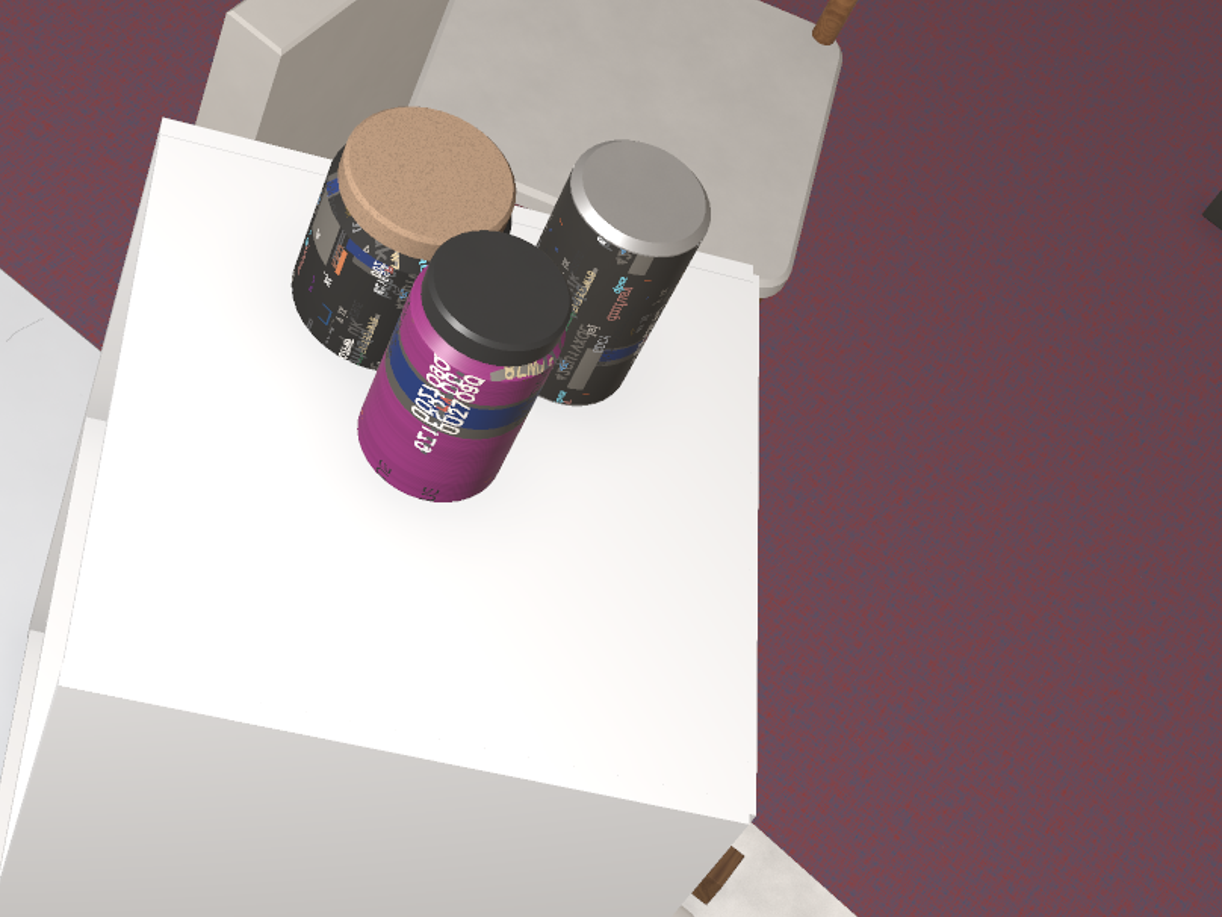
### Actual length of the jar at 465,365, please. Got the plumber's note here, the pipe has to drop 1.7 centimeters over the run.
12.9 centimeters

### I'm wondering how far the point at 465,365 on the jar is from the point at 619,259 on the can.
9.5 centimeters

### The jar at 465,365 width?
6.8 centimeters

